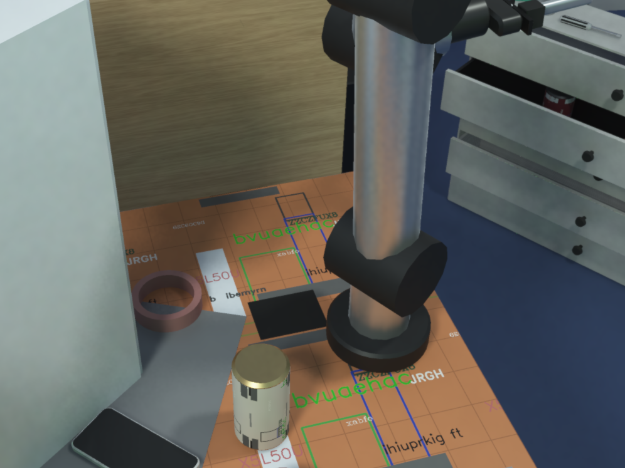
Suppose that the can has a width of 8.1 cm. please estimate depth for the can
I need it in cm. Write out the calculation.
Actual size ≈ 8.1 cm (as stated)
Opposite edges: (233, 396), (289, 396)
Size in the image = 289 − 233 = 56 px
Focal length ≈ 930 px
Distance = focal length × actual size / size in the image = 930 × 8.1 / 56 = 134.5 cm
